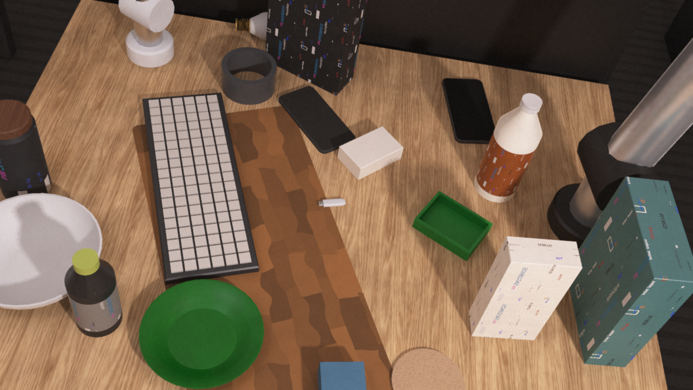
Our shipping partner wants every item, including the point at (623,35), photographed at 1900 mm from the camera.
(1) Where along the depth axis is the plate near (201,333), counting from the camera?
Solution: 997 mm.
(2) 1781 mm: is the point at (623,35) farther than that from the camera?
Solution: No.
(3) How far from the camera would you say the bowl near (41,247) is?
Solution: 1048 mm.
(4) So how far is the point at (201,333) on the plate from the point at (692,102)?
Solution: 701 mm.
